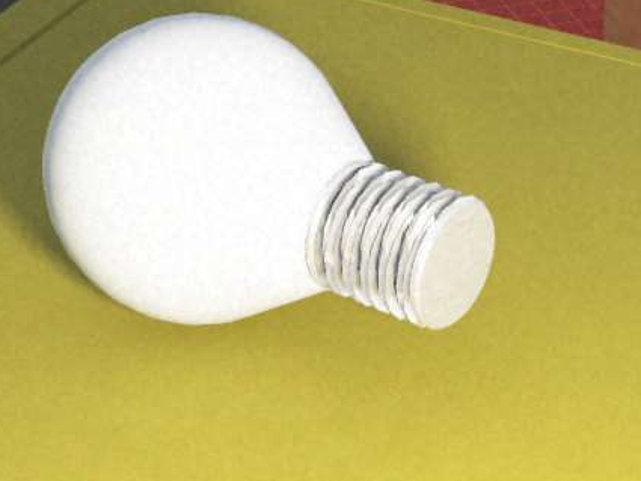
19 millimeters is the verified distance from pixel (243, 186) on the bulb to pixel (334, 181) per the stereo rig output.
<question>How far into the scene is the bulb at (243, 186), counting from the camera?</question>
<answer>That's 724 millimeters.</answer>
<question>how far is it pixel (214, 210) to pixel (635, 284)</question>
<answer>110 millimeters</answer>
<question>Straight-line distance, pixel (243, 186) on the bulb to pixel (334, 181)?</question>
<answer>I get 19 millimeters.</answer>
